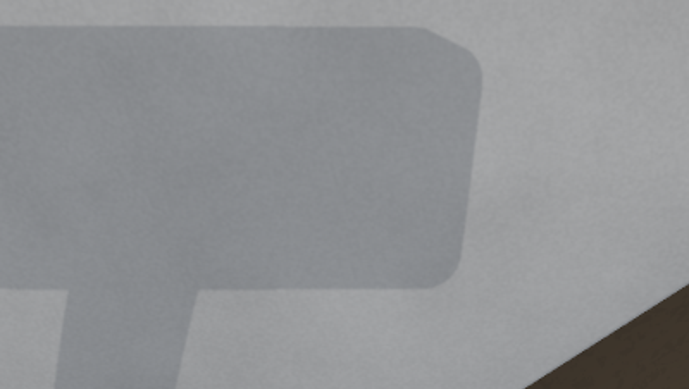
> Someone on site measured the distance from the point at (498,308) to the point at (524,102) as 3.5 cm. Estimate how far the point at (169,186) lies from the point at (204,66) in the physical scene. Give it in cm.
2 cm
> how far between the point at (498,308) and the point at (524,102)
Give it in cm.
Using the given value, 3.5 cm.
